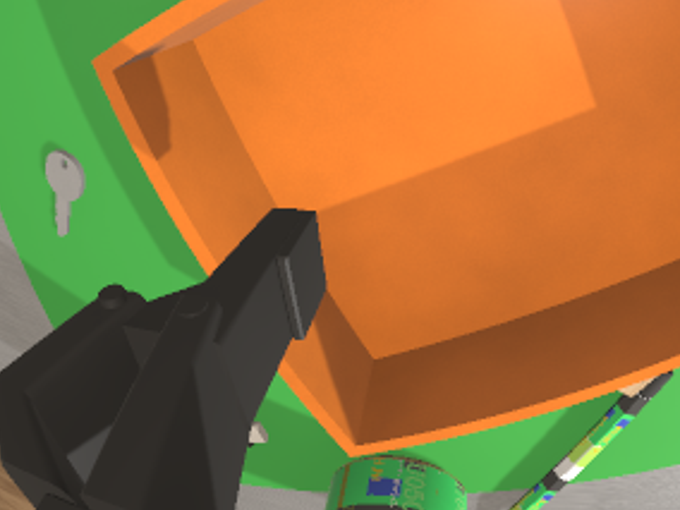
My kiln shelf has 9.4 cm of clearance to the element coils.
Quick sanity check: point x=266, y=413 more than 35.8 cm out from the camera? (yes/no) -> No
